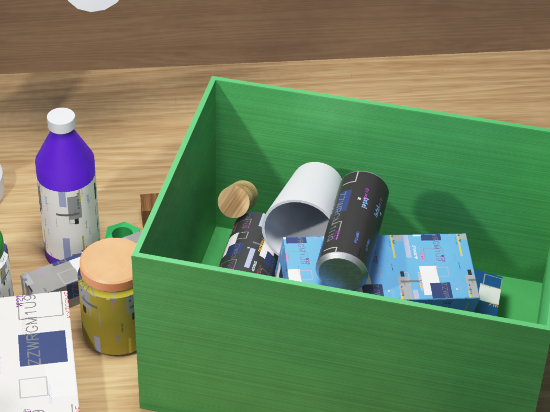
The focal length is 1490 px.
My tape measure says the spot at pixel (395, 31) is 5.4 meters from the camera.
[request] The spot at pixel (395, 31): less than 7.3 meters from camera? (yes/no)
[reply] Yes
